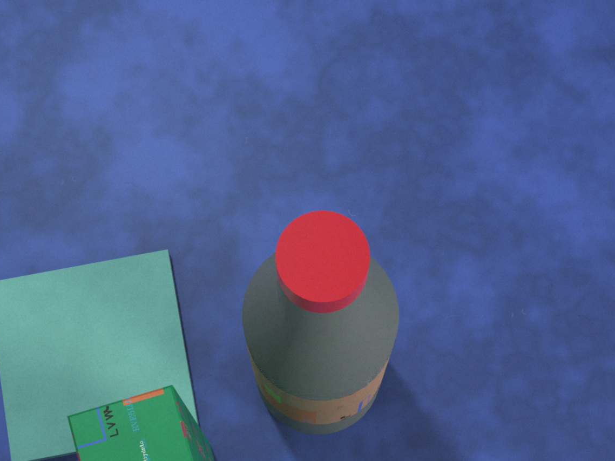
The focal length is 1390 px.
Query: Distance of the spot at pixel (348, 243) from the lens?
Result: The spot at pixel (348, 243) has a depth from the camera of 44.1 cm.
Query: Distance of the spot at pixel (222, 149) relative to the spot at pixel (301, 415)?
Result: Taking depth into account, the spot at pixel (301, 415) and the spot at pixel (222, 149) are 15.8 cm apart.
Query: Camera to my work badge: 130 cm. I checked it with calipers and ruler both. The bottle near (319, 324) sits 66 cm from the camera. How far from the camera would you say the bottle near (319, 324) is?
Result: The z-distance from the camera to the bottle near (319, 324) is 66 cm.
